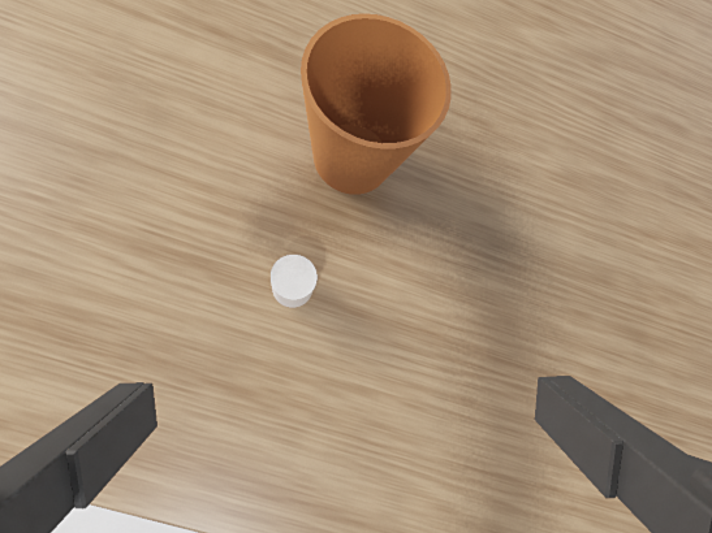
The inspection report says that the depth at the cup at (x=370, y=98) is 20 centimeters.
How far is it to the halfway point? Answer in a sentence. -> Going by the figure you gave, it's 10 centimeters.
